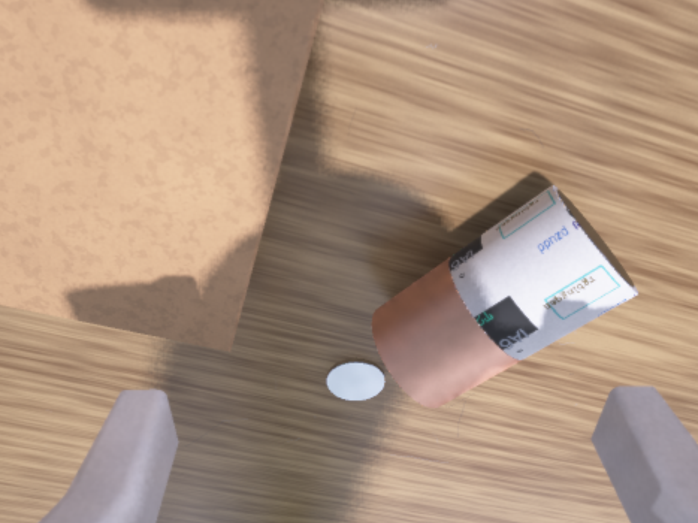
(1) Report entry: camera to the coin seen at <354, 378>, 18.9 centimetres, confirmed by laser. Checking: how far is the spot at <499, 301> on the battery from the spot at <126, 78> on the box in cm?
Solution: 9.6
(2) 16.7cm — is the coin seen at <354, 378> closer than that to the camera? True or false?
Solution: false
